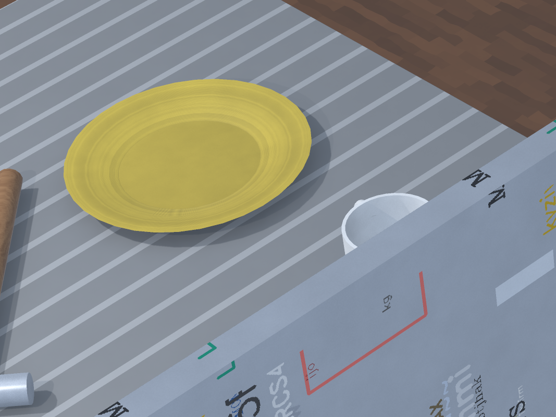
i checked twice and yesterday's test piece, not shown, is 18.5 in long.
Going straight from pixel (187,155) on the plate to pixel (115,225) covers 5 in.
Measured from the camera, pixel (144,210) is 79.9 in away.
